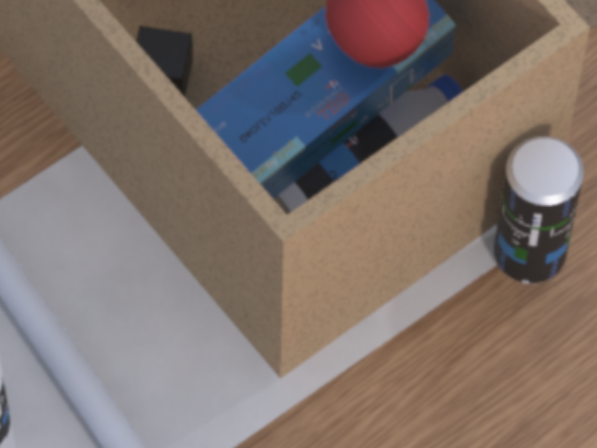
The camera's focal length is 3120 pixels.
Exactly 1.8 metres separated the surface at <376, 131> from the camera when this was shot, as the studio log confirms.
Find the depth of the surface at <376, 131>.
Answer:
1.8 metres
